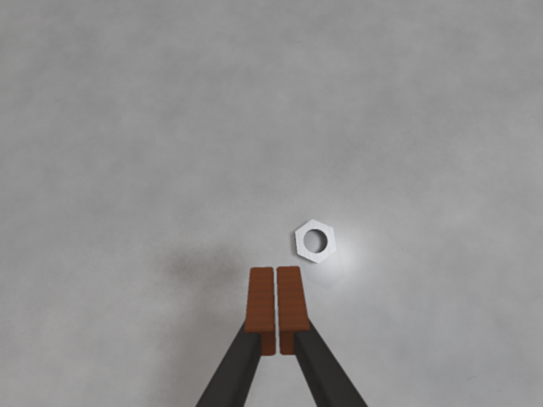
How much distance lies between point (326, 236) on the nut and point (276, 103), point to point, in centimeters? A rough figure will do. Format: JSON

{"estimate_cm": 18}

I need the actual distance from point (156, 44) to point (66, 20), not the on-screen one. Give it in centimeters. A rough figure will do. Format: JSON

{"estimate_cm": 15}

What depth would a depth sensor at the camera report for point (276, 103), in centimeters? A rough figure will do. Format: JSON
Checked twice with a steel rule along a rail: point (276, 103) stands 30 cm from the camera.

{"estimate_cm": 30}

